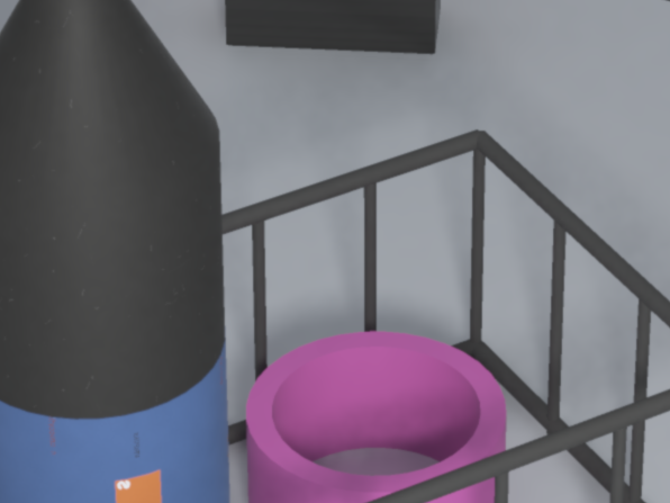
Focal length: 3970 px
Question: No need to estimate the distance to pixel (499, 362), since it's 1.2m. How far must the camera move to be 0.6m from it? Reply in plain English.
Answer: It works out to 0.6m.

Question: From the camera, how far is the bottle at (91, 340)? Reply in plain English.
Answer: The camera sees the bottle at (91, 340) at a depth of 0.98m.

